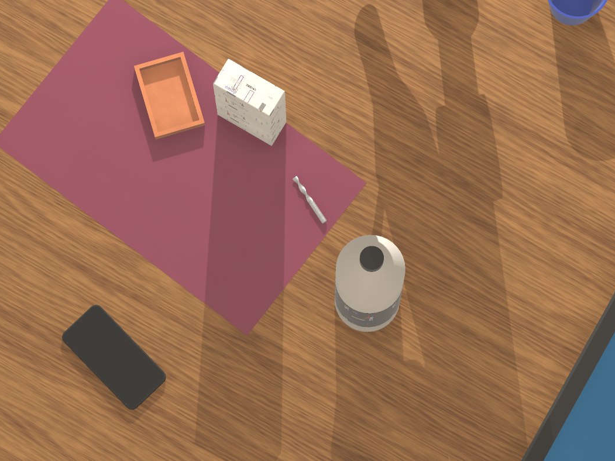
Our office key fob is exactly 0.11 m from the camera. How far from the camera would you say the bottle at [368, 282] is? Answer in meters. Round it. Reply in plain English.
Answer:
Measured from the camera, the bottle at [368, 282] is 3.4 m away.
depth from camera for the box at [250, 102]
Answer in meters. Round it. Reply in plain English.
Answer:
In camera coordinates, the box at [250, 102] has a depth of 3.6 m.
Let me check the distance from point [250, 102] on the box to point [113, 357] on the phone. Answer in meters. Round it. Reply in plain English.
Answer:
The Euclidean distance from point [250, 102] on the box to point [113, 357] on the phone measures 0.4 m.
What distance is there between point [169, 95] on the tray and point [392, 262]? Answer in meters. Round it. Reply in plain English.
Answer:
The vector from point [169, 95] on the tray to point [392, 262] has a length of 0.5 m.
